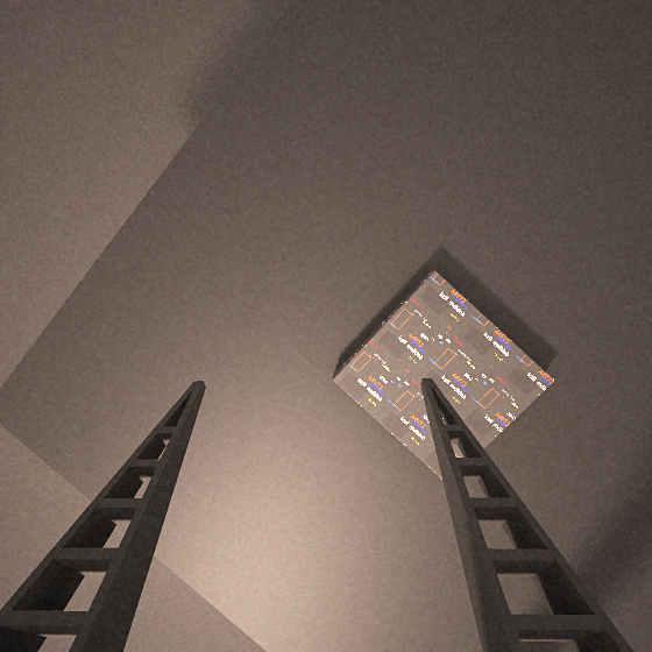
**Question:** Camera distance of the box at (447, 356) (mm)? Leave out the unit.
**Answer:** 360

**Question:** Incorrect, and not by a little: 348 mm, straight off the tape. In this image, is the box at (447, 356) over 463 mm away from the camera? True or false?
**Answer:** false

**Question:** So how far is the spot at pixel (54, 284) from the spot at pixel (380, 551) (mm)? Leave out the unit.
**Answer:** 1315

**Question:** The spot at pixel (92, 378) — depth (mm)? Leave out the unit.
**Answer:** 399

